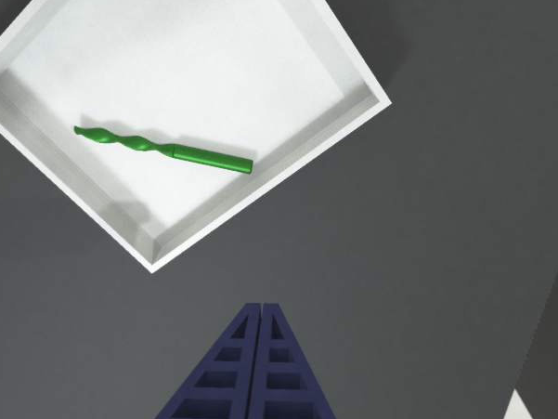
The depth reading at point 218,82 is 18.9 cm.
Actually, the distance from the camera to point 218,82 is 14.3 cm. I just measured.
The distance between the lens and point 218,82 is 14.3 cm.
